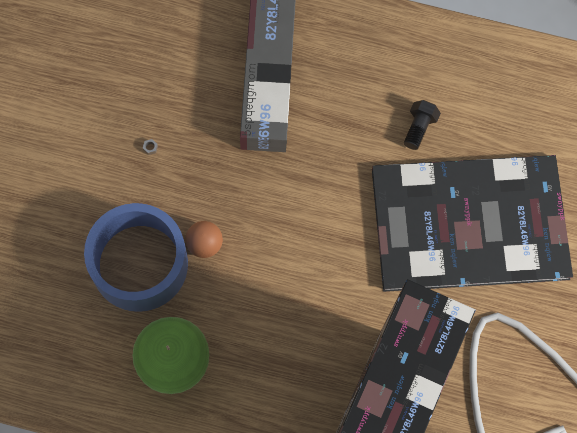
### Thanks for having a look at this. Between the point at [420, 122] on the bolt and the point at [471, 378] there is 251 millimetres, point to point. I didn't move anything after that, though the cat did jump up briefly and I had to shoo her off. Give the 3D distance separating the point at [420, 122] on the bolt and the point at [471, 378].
A straight line from the point at [420, 122] on the bolt to the point at [471, 378] would be 251 millimetres long.

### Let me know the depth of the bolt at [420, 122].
The camera sees the bolt at [420, 122] at a depth of 1137 millimetres.

